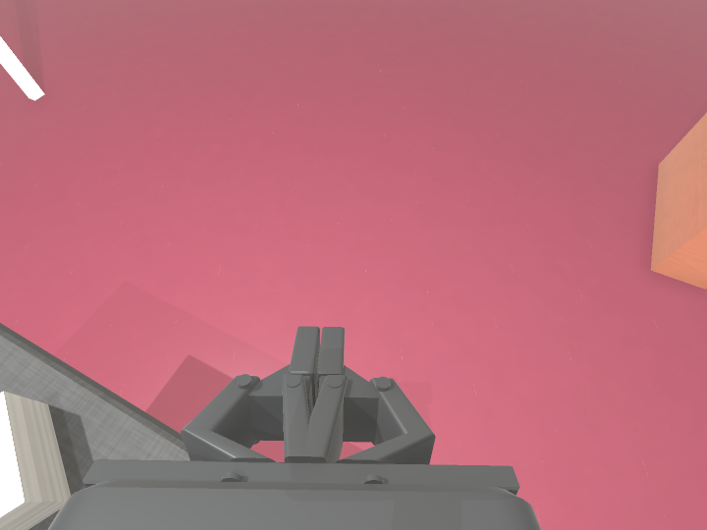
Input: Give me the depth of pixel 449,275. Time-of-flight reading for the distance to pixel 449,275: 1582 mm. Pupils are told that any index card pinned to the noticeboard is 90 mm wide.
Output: The camera is 1582 mm from pixel 449,275.
